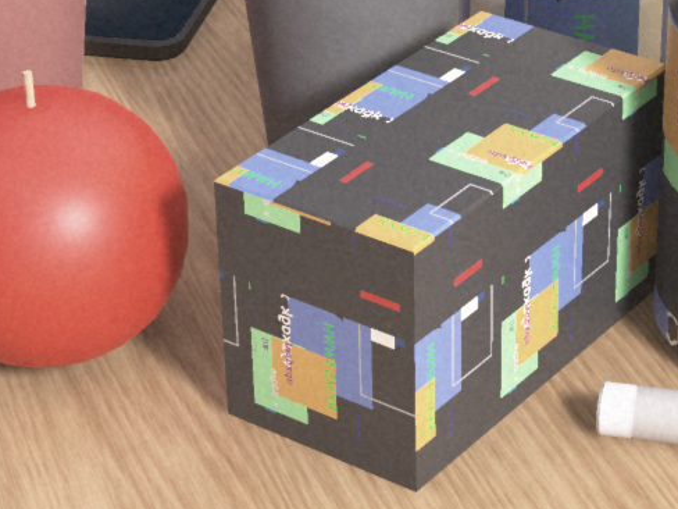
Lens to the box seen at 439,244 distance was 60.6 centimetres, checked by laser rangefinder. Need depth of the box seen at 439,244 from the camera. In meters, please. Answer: 0.606 metres.
